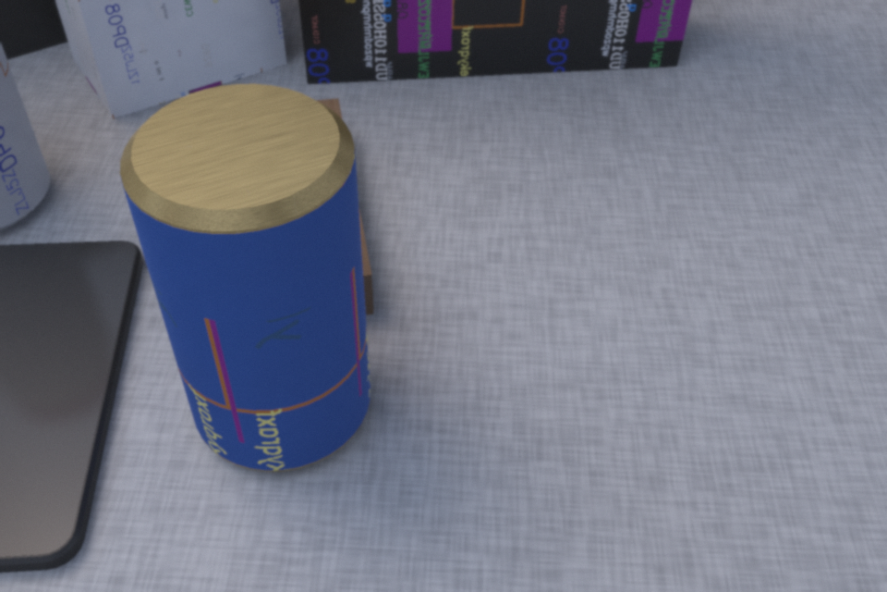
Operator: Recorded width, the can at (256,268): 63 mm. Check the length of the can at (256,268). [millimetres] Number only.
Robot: 131
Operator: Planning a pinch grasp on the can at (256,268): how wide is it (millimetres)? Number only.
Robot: 63
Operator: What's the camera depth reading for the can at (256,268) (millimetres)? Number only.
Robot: 250
